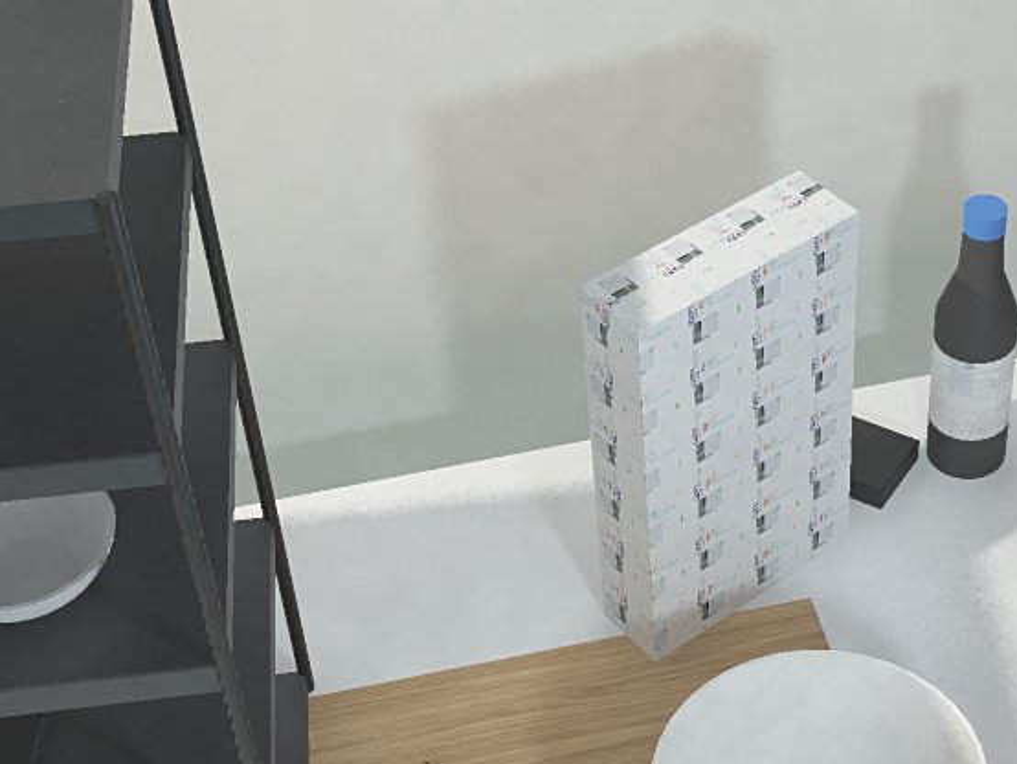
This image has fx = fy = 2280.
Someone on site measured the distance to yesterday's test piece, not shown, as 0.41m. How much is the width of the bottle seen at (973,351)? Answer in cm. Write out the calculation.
Distance from the camera ≈ 160.9 cm
Edge pixels: (933, 333), (1015, 339)
Apparent size = sqrt((1015 - 933)^2 + (339 - 333)^2) = 82 px
Physical size = distance from the camera * apparent size / focal length = 160.9 * 82 / 2280 = 5.8 cm
